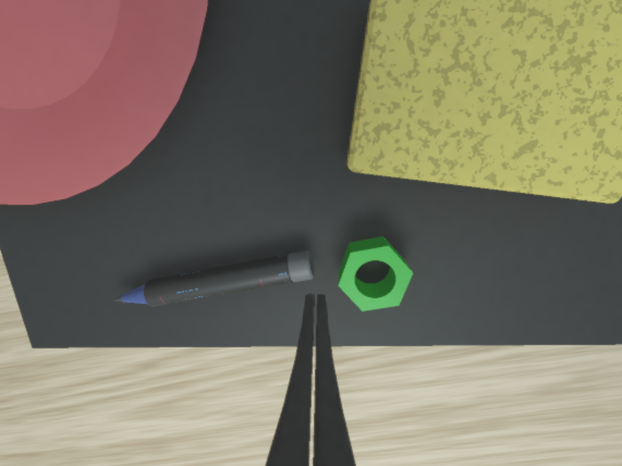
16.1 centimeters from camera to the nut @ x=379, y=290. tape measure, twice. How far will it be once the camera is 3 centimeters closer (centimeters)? It works out to 13.1 centimeters.
